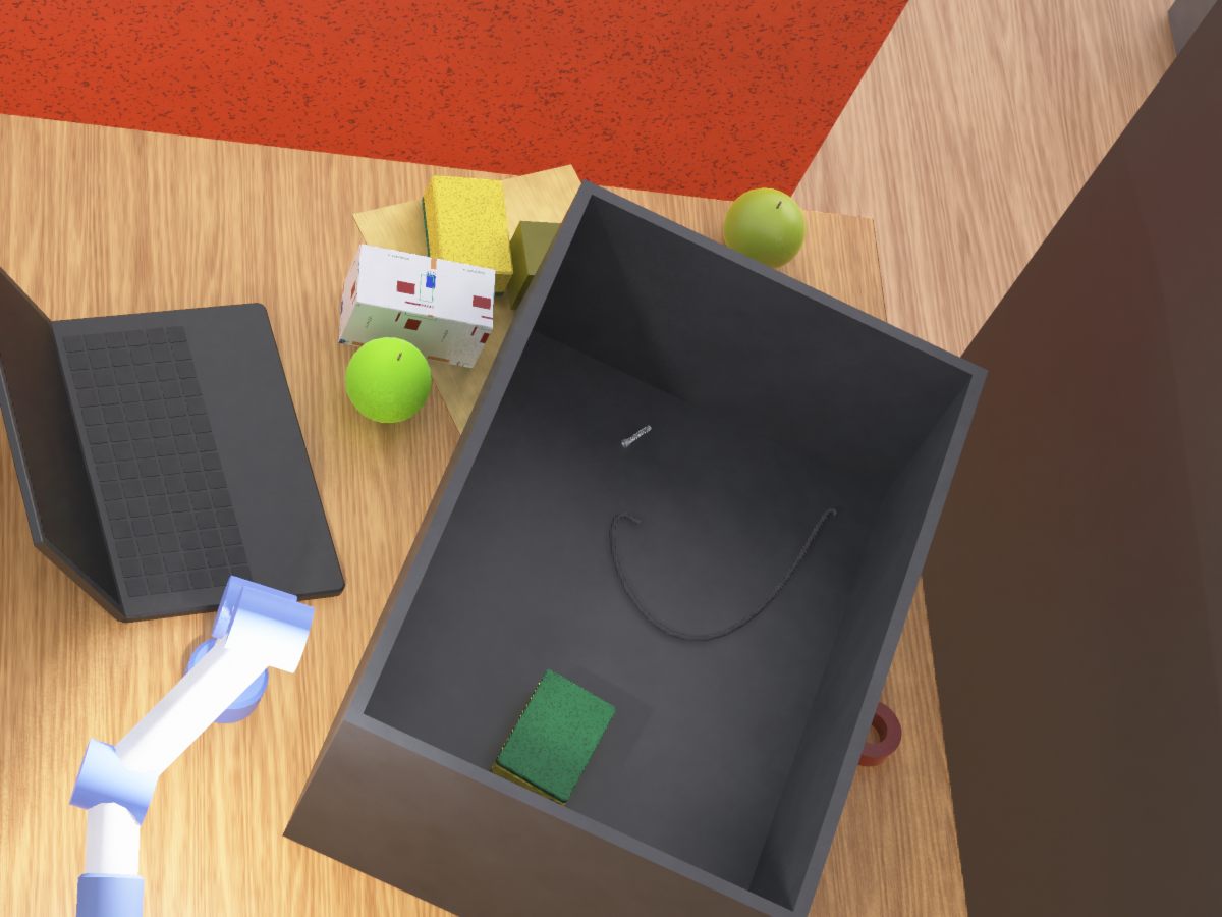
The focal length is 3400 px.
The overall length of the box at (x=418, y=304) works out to 0.14 m.
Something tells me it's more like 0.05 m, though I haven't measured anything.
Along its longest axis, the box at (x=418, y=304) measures 0.14 m.
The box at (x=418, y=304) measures 0.08 m across.
